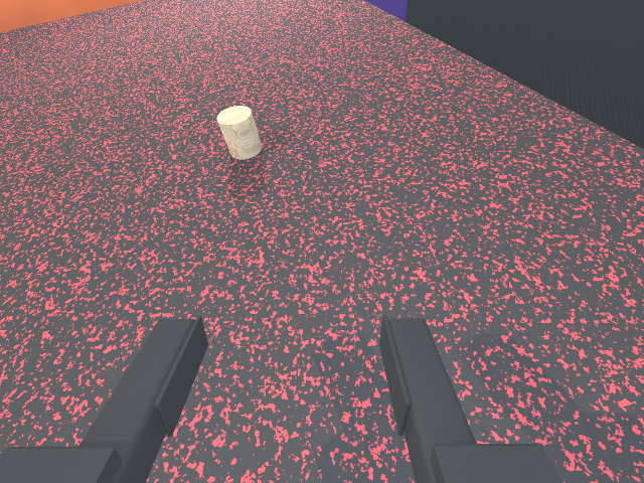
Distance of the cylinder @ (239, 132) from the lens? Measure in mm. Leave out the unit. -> 253
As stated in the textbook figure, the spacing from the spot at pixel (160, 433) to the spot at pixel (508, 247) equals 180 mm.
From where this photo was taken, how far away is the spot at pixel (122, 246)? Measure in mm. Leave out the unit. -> 204
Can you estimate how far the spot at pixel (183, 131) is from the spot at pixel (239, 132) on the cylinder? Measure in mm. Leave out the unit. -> 90
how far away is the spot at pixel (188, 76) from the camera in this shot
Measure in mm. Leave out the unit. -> 361
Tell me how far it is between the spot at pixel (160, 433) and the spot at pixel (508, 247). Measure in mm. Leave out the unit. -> 180
